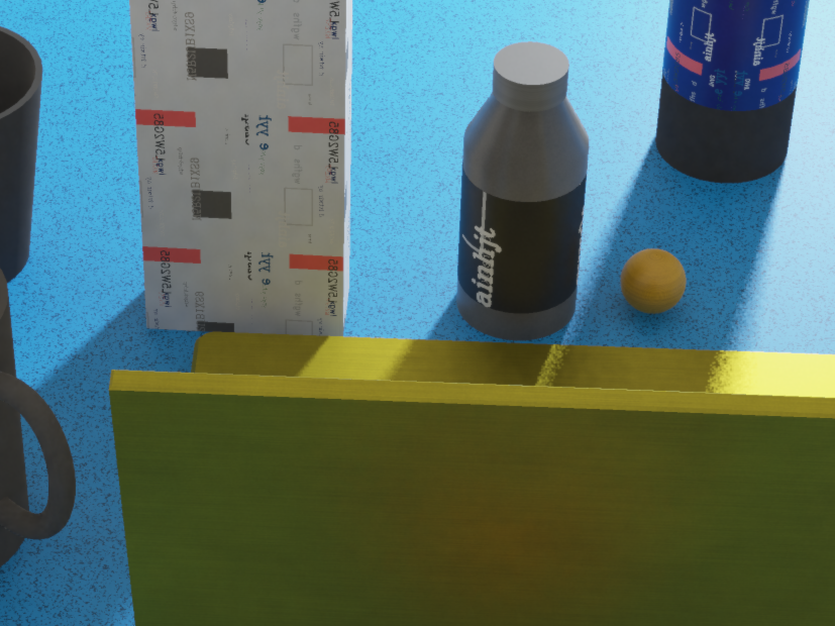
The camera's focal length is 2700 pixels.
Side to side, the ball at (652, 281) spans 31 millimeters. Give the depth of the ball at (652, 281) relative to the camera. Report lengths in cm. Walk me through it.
Physical size: about 3.1 cm (as stated)
Edge pixels: (620, 281), (685, 281)
Apparent size = 685 - 620 = 65 px
Distance = focal length * physical size / apparent size = 2700 * 3.1 / 65 = 128.8 cm
